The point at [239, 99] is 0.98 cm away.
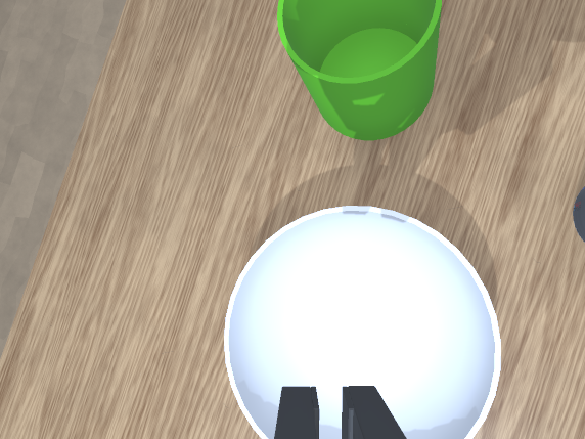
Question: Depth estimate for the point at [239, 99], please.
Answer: It looks closer to 35.1 cm, so I'd double-check that 0.98 cm.

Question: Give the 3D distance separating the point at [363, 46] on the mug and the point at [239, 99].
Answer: 9.9 cm

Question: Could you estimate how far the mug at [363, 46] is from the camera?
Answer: 32.7 cm

